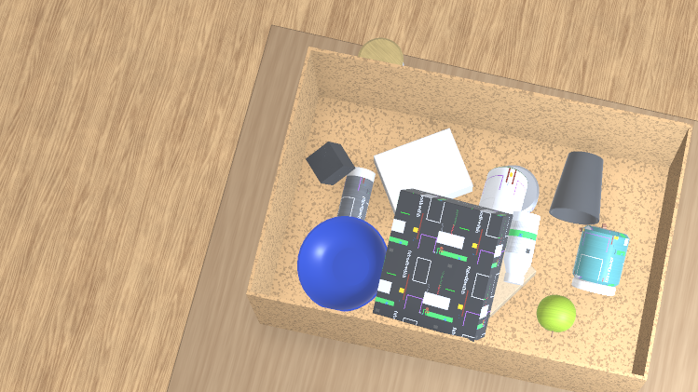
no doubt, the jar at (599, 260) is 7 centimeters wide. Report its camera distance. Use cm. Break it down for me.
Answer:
True span = 7.0 cm, as given
Edges: (577, 255), (622, 266)
Apparent span = √((622 - 577)² + (266 - 255)²) = 46 px
Focal length ≈ 1700 px
Depth = focal length × true span / apparent span = 1700 × 7.0 / 46 = 258.7 cm
